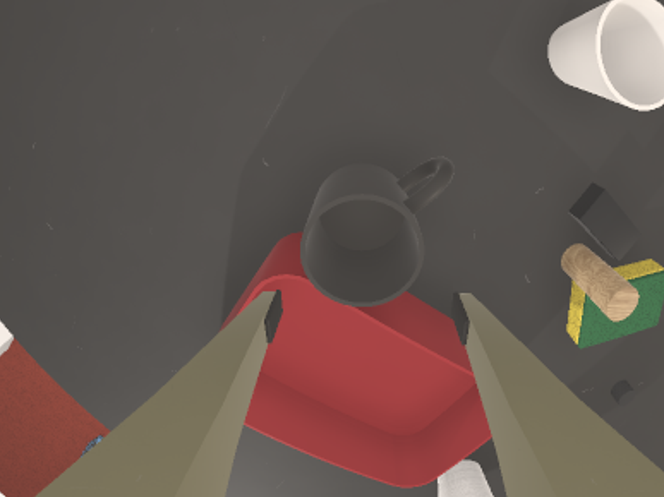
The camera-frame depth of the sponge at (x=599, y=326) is 29.3 cm.
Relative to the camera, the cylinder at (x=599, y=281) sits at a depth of 24.5 cm.
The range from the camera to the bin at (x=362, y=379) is 36 cm.
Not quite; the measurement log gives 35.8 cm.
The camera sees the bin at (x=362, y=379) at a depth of 35.8 cm.
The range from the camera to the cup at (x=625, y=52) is 19.9 cm.
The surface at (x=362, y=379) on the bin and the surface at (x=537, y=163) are 24.2 cm apart.
